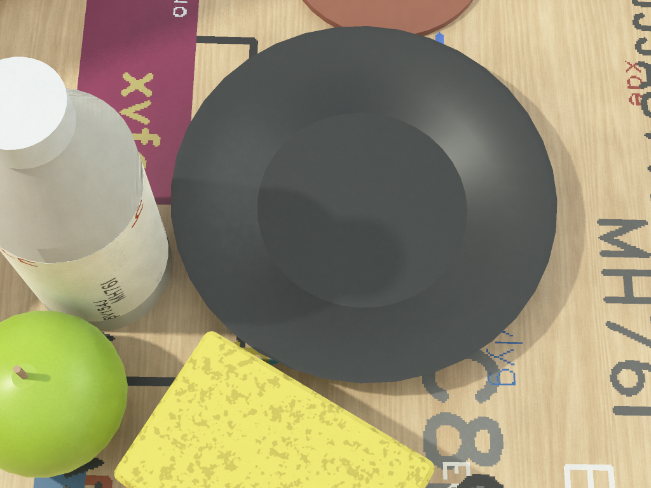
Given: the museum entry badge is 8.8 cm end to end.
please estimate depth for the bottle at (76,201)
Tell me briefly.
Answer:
Roughly 32 cm.
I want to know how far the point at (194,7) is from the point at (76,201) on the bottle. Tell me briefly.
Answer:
About 18.2 cm, straight-line.
